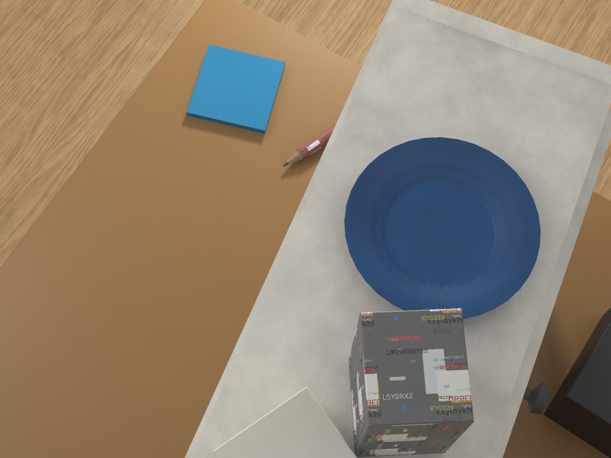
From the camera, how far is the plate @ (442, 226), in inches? 31 in
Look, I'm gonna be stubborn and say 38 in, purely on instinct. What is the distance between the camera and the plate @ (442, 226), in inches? 31 in
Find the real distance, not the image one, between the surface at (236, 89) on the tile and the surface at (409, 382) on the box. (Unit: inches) 26 in
